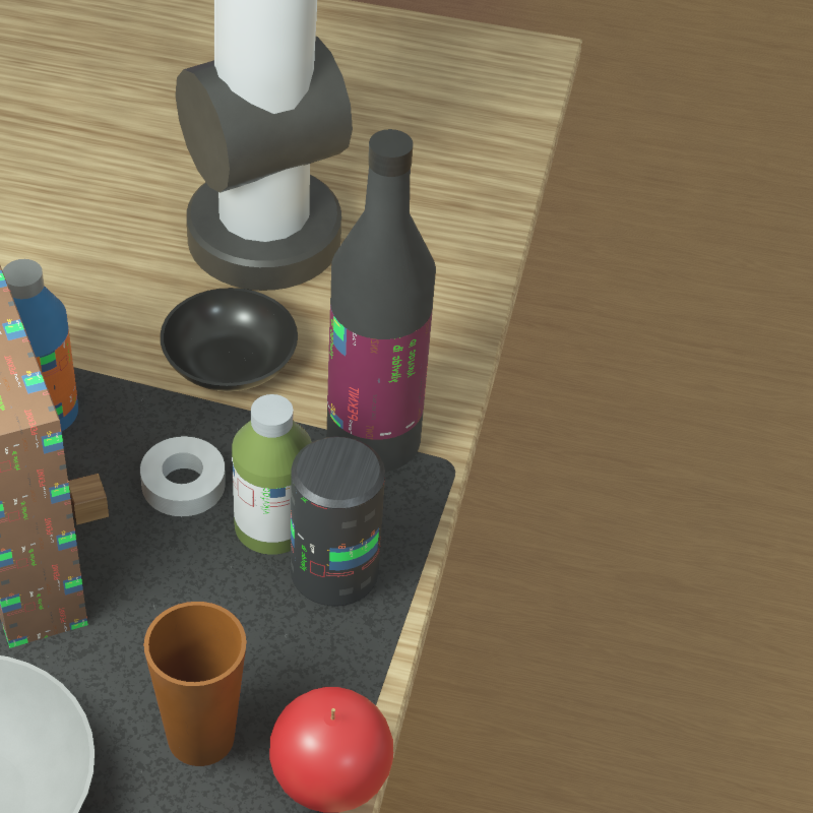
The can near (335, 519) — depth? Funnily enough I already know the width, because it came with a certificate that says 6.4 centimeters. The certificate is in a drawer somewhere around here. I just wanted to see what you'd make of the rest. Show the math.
Physical size = 6.4 cm (as stated)
Edges: (291, 521), (381, 521)
Size in pixels = 381 - 291 = 90 px
Focal length ≈ 1760 px
Depth = focal length * physical size / size in pixels = 1760 * 6.4 / 90 = 125.2 cm
